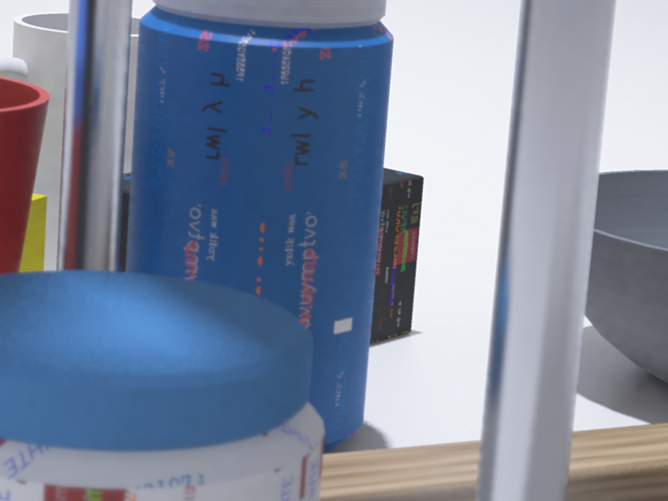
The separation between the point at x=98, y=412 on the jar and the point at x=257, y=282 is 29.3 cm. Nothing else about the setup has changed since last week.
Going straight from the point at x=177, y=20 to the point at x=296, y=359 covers 28.2 cm.
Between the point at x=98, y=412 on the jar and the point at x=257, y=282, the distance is 29.3 cm.
